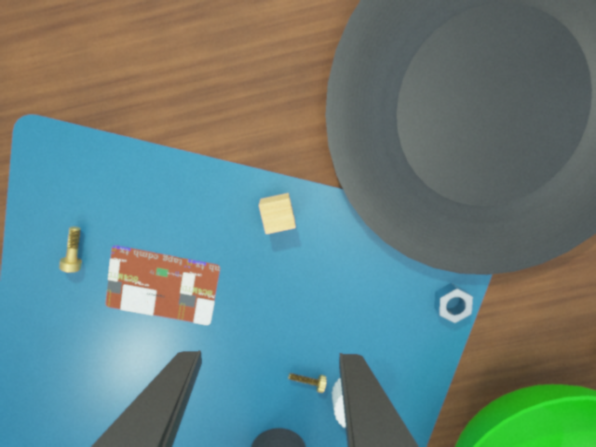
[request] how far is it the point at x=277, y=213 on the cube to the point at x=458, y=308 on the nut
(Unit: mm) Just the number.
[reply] 172
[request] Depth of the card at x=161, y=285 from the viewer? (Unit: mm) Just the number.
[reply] 352
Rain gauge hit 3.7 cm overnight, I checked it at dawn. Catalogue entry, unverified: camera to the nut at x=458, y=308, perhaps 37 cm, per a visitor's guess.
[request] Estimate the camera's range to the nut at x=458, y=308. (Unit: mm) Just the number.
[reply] 359
